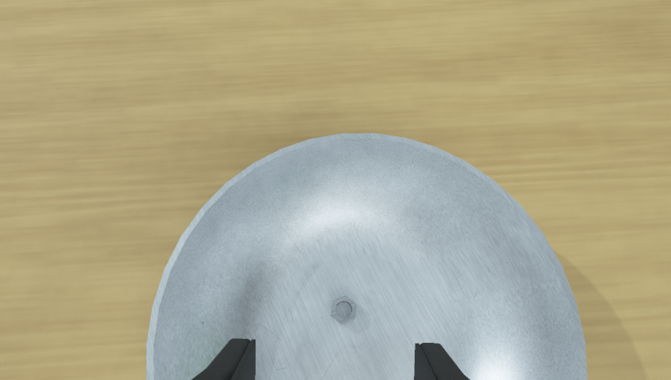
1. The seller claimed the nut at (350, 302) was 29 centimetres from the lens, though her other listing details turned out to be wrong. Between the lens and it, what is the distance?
19.9 centimetres
